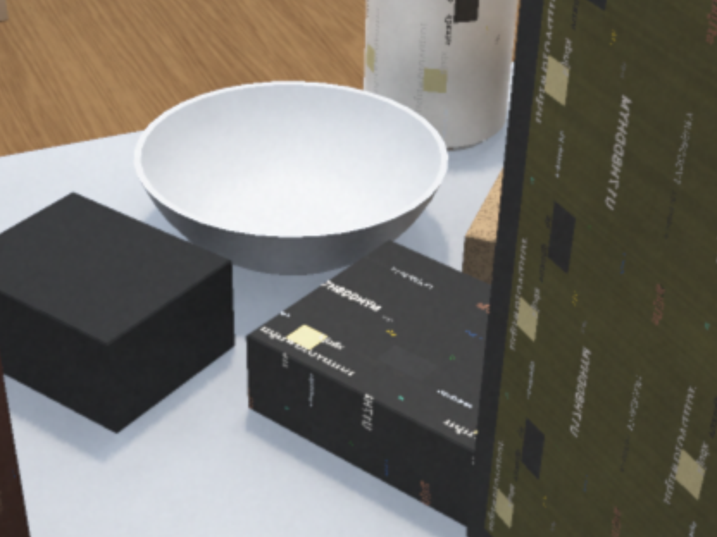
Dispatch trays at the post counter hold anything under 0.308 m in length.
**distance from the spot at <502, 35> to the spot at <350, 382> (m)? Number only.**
0.273

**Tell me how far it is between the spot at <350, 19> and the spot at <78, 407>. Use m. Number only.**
1.902

